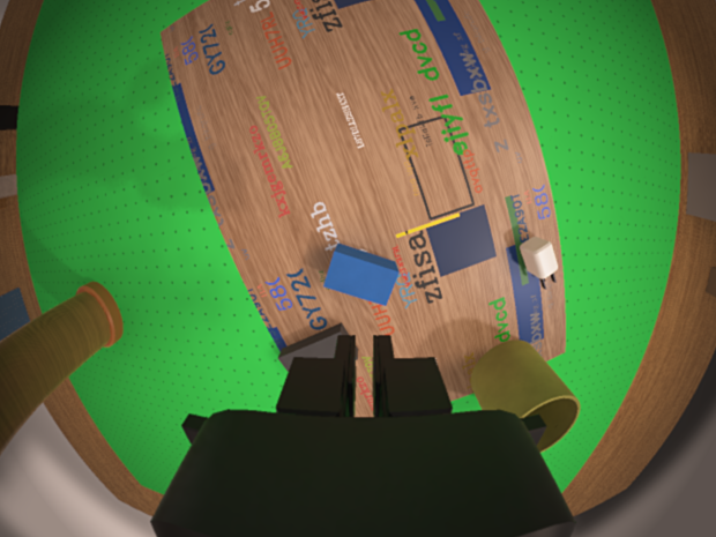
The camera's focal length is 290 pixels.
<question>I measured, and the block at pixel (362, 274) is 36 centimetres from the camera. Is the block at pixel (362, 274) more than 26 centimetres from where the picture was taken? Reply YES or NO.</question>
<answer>YES.</answer>
